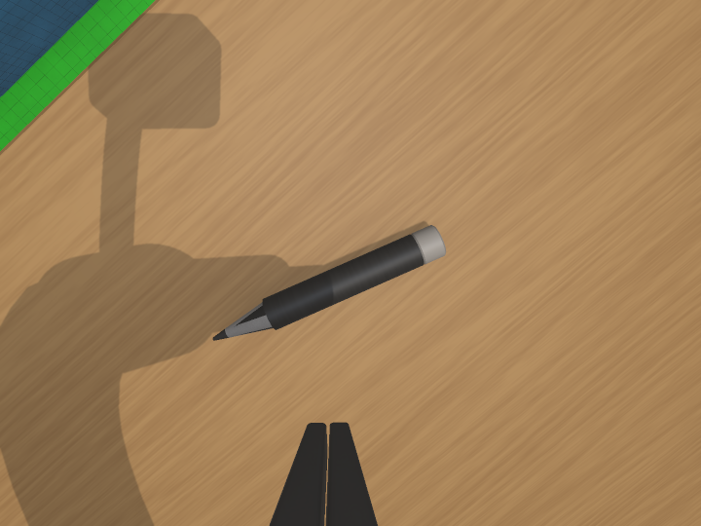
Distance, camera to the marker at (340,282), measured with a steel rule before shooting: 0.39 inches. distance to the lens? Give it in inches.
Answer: 0.39 inches can't be right. It looks like about 9.1 inches.
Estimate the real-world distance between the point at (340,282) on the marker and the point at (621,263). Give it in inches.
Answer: 7.1 inches
